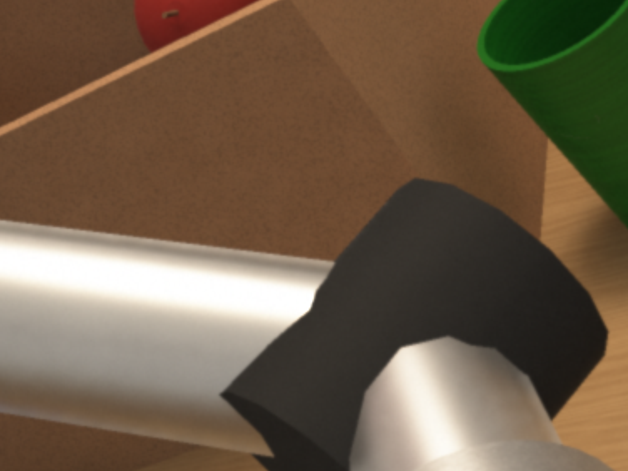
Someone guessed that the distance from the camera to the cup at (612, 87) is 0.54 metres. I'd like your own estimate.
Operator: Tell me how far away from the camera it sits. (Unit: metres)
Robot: 0.627 metres
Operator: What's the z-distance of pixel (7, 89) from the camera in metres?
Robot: 0.889 metres
